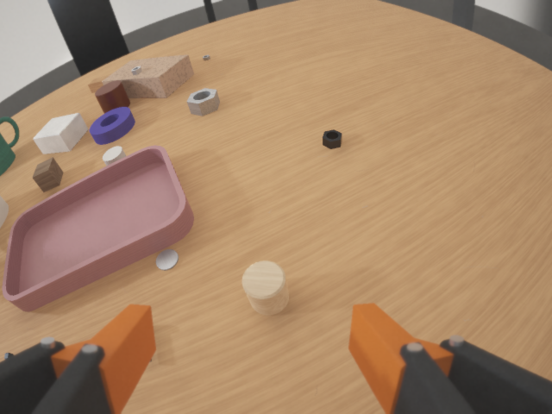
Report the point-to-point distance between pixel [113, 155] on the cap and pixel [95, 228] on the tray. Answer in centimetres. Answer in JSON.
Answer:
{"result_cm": 10}
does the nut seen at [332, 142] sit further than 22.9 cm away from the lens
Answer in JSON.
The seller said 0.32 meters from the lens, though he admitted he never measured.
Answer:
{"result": true}
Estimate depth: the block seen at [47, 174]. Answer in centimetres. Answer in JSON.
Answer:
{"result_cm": 33}
